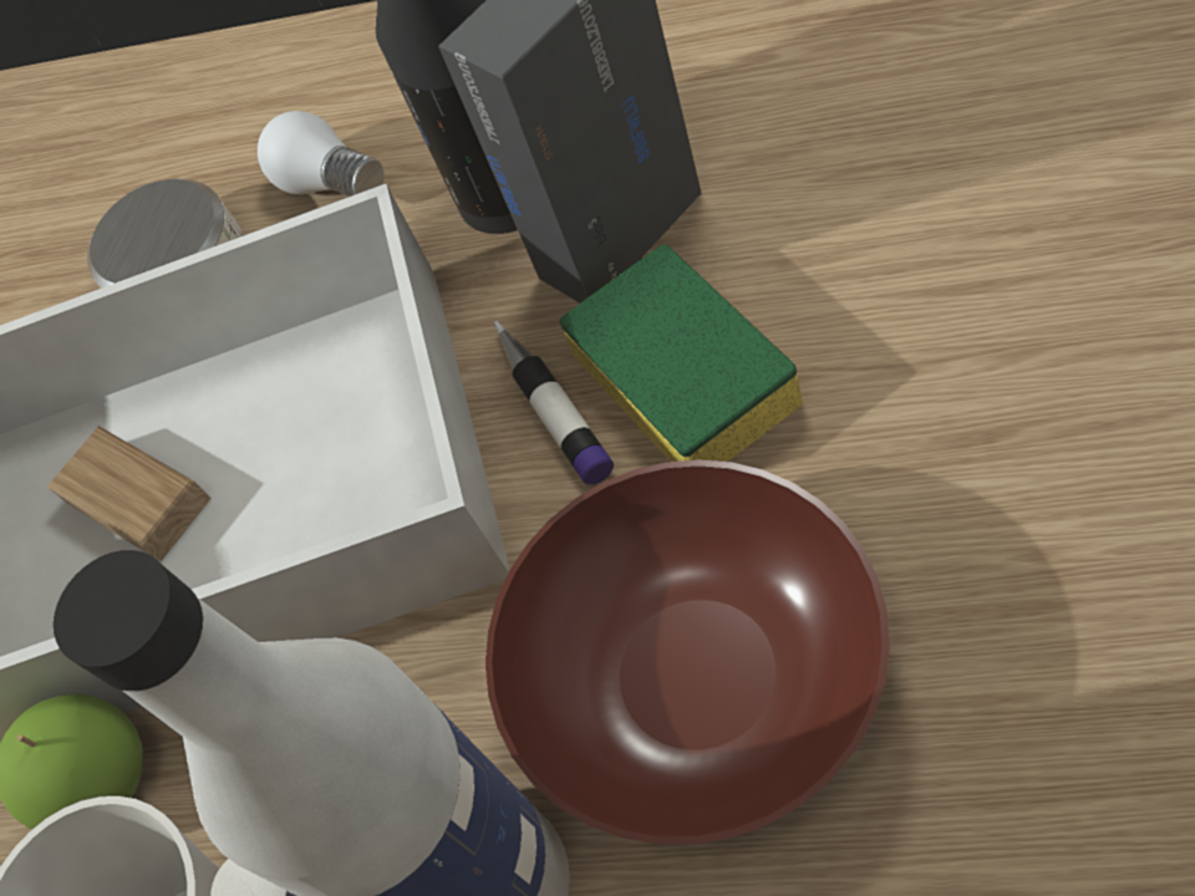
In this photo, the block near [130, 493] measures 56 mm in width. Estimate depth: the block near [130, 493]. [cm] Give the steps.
Actual size ≈ 5.6 cm, as given
Endpoints: (107, 527), (151, 456)
Size in pixels = sqrt((151 - 107)^2 + (527 - 456)^2) = 84 px
Focal length ≈ 1340 px
Distance from the camera = focal length * actual size / size in pixels = 1340 * 5.6 / 84 = 89.3 cm
